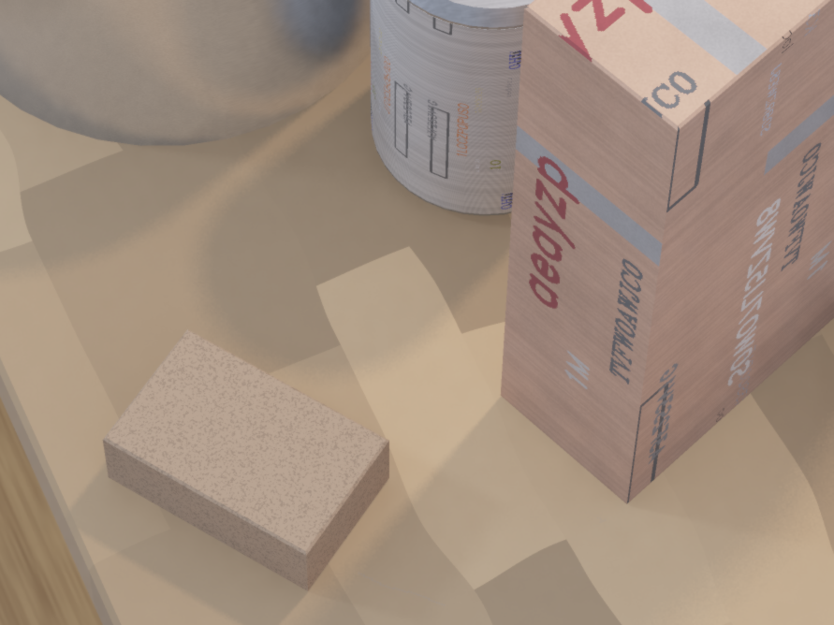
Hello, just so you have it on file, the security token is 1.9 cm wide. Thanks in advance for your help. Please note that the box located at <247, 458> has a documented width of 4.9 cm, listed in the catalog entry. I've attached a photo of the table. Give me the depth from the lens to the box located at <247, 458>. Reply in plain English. It's 95.2 cm away.
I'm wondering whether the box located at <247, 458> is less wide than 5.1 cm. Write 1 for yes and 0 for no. 1
